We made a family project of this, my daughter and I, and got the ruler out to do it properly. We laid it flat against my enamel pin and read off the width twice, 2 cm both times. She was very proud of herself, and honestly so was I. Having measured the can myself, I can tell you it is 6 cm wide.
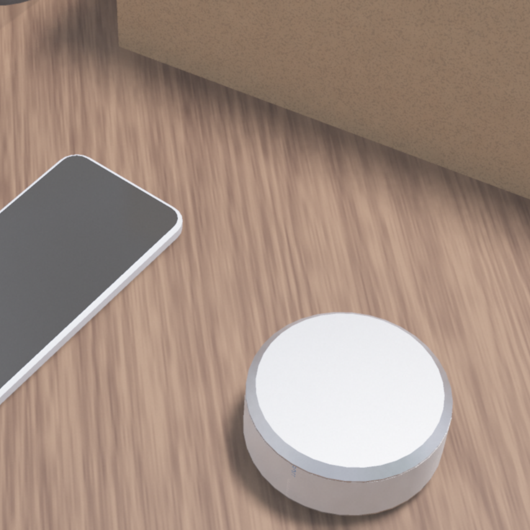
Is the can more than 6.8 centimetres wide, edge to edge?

no

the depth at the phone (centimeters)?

47.6

